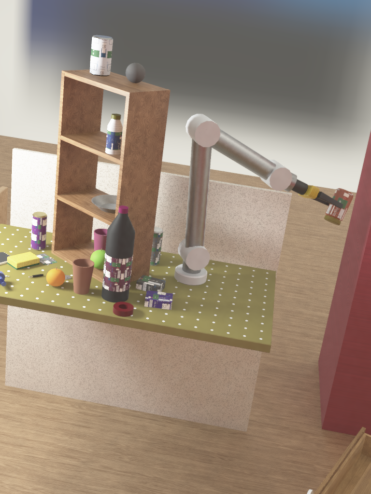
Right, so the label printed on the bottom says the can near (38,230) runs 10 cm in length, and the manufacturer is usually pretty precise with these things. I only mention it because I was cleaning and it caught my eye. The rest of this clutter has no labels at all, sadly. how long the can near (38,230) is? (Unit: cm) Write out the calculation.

Real size = 10.0 cm (your figure)
Answer: 10.0 cm
